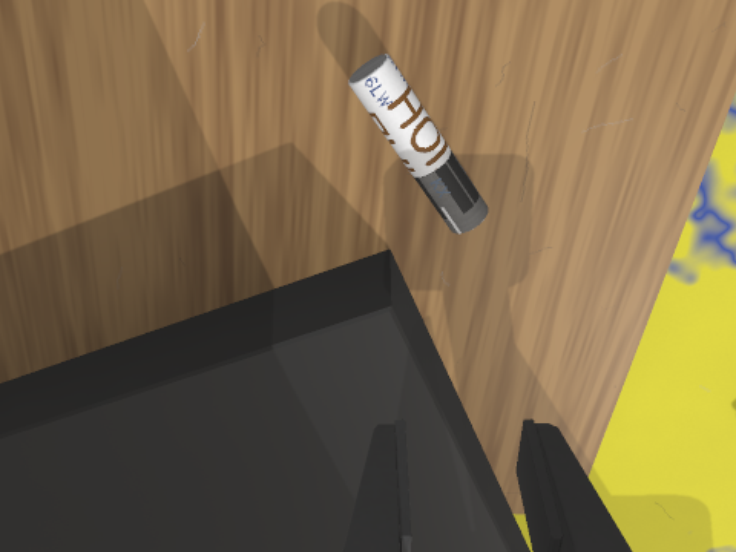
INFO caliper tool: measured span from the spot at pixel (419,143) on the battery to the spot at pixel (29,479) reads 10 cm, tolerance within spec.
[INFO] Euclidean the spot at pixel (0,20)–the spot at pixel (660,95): 11 cm
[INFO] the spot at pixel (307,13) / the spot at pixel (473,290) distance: 6 cm
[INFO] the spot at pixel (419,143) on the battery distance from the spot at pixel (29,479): 10 cm
